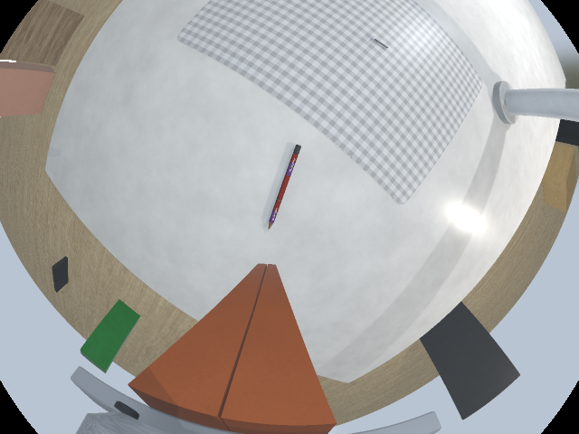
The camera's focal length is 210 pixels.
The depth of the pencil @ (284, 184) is 25.7 centimeters.
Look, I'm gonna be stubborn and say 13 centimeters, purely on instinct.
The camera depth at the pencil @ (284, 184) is 25.7 centimeters.
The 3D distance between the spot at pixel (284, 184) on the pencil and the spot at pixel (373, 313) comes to 29.9 centimeters.
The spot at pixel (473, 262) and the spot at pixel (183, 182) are 58.6 centimeters apart.
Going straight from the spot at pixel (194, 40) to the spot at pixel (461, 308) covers 241.5 centimeters.
